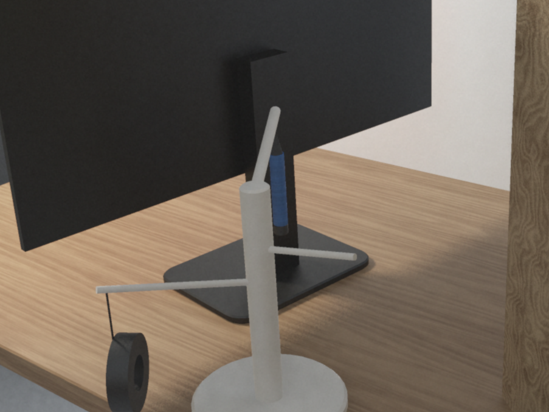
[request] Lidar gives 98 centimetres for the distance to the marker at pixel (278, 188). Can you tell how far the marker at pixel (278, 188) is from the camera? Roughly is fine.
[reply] 98 centimetres.
